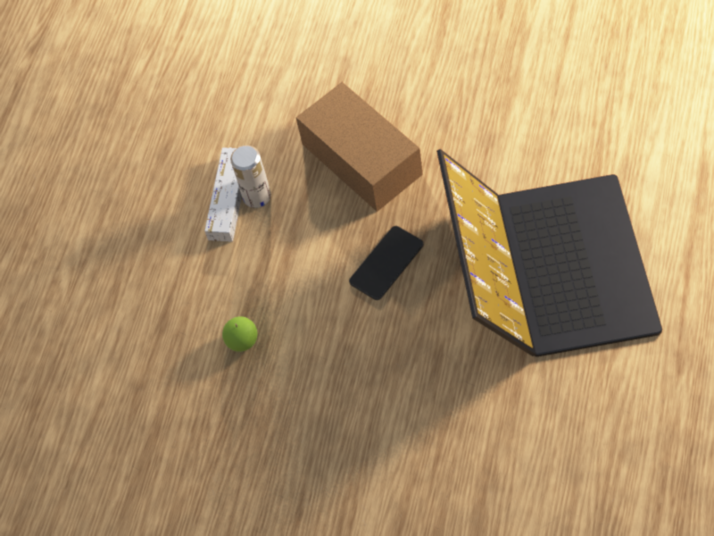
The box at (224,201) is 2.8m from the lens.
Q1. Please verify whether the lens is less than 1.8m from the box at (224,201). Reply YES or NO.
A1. NO

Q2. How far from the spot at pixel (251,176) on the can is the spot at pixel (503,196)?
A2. 0.52m

